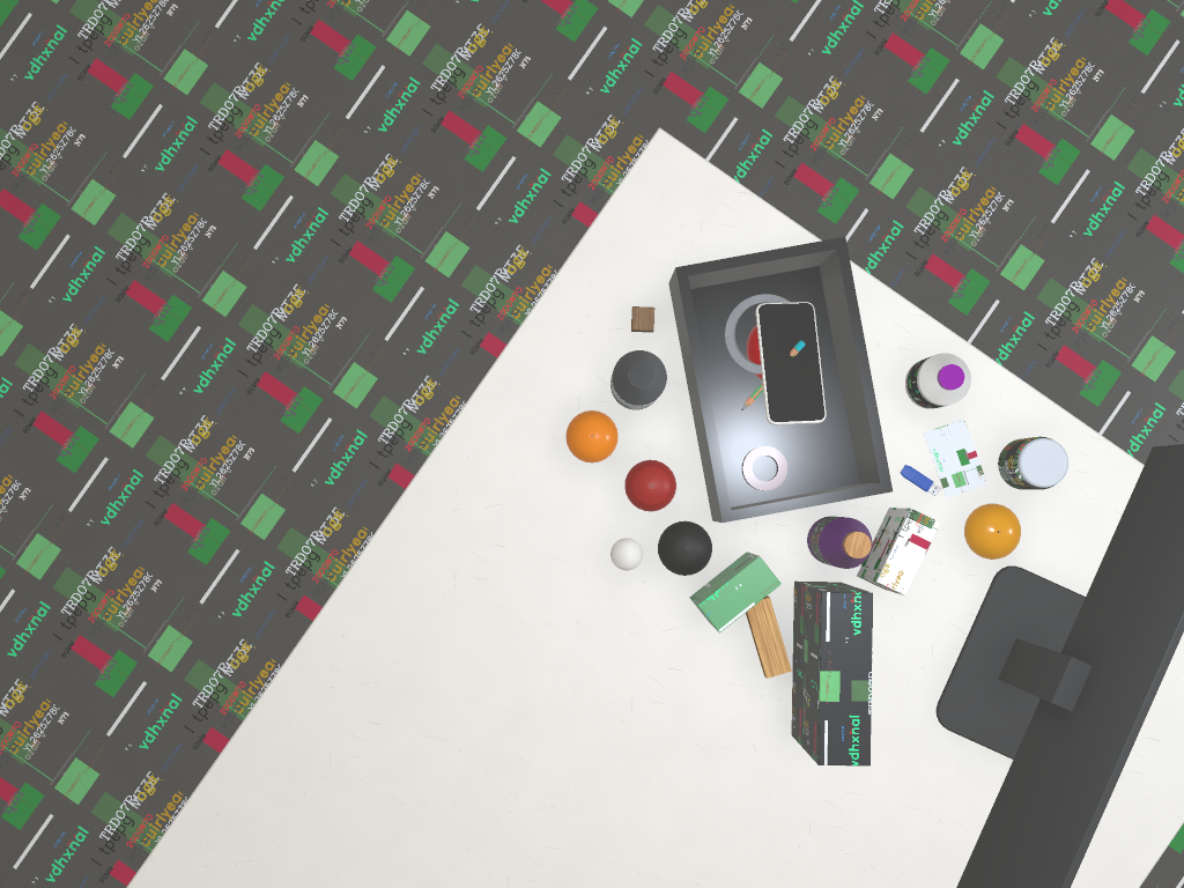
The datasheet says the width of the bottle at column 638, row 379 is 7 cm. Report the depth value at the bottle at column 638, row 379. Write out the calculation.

Real size ≈ 7.0 cm (your figure)
Edge pixels: (616, 400), (658, 358)
Size in pixels = √((658 − 616)² + (400 − 358)²) = 59 px
Focal length ≈ 1960 px
Depth = focal length × real size / size in pixels = 1960 × 7.0 / 59 = 232.5 cm
